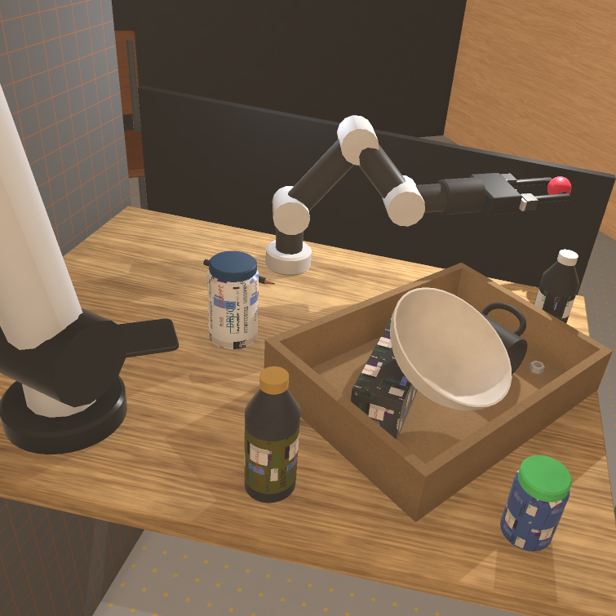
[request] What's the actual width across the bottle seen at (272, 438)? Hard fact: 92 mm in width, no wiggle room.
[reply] 92 mm
